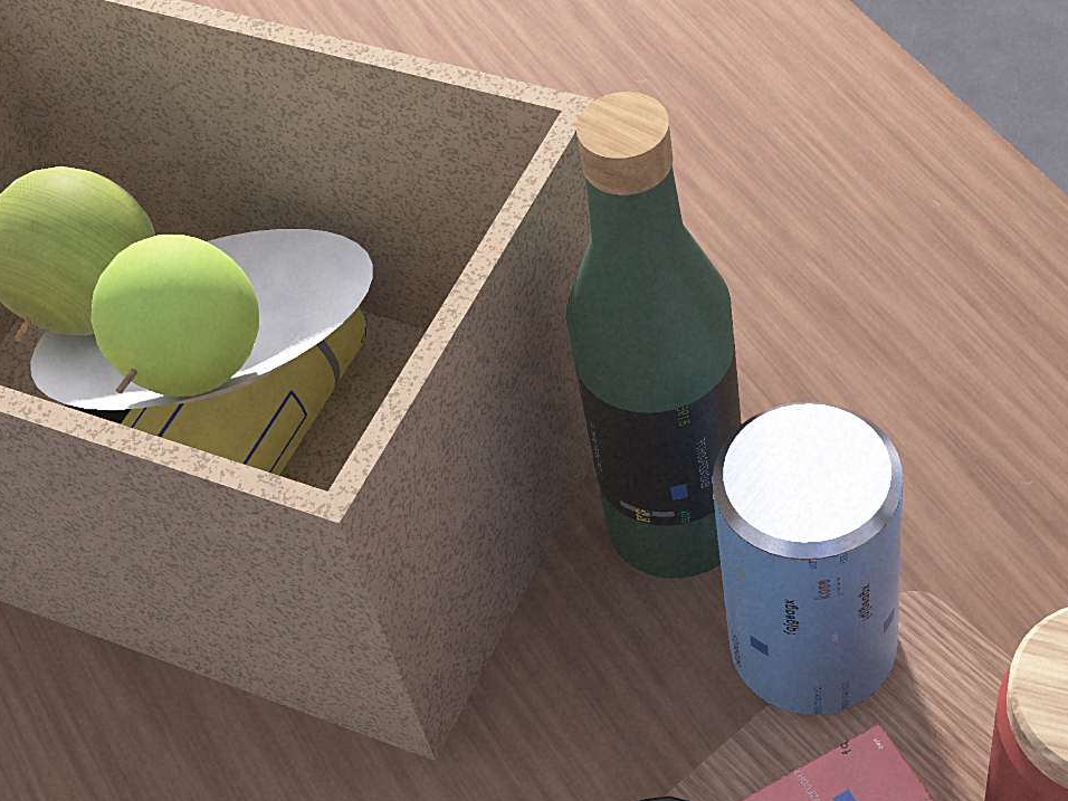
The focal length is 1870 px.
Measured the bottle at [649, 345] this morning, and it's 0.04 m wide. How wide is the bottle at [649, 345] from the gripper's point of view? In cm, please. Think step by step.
True size = 4.0 cm, as given
There's nothing to calculate: the width is 4.0 cm.
